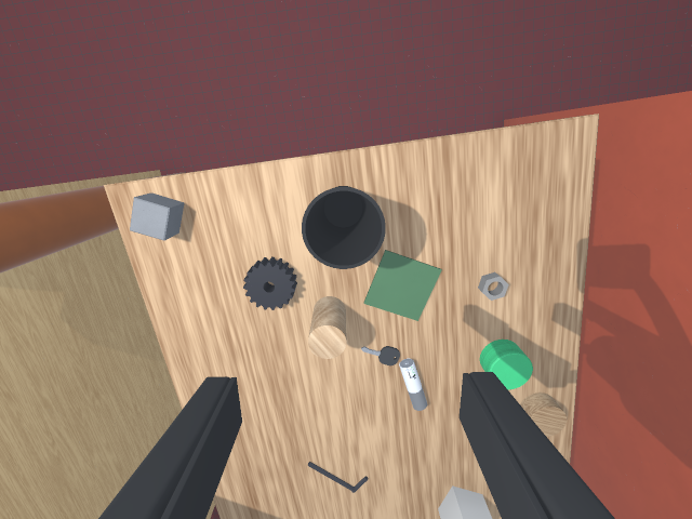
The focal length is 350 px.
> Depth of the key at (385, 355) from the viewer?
Around 41.9 cm.
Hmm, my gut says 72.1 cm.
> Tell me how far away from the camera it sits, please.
Around 41.9 cm.
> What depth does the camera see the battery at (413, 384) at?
Around 41.4 cm.
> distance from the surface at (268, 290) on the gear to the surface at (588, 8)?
Around 114.2 cm.
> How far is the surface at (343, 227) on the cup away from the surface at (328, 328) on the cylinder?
Around 10.6 cm.
